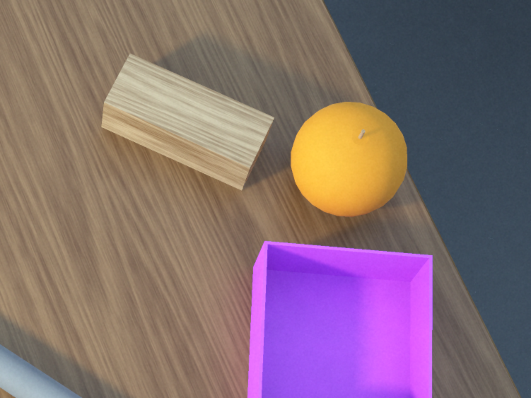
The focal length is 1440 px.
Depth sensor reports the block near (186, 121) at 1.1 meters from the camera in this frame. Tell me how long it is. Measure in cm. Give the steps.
Distance ≈ 110.0 cm, as given
Endpoints: (112, 88), (259, 154)
Size in the image = sqrt((259 - 112)^2 + (154 - 88)^2) = 161 px
Physical size = distance * size in the image / focal length = 110.0 * 161 / 1440 = 12.3 cm
